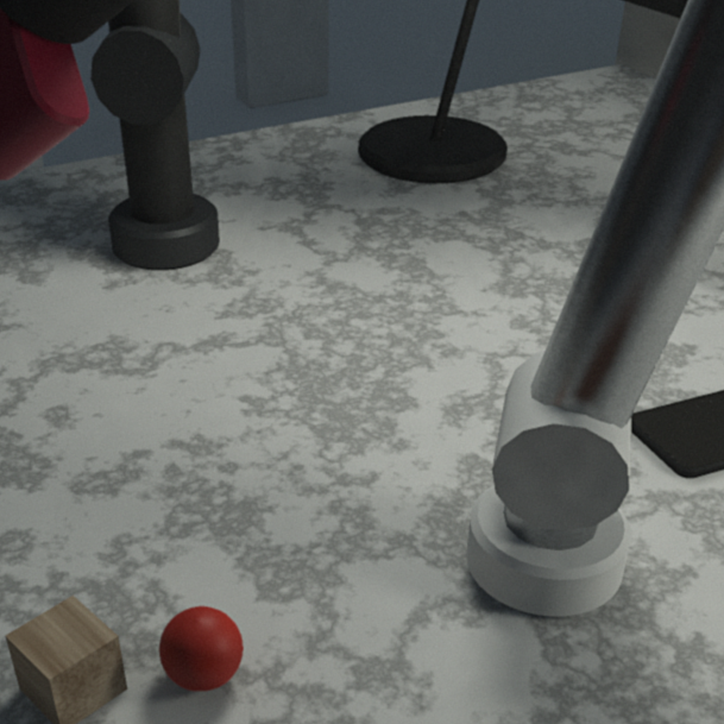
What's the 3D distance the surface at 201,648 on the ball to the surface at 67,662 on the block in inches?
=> 2.5 inches
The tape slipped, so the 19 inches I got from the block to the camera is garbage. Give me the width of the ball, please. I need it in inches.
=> 1.6 inches
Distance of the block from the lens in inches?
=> 19.5 inches
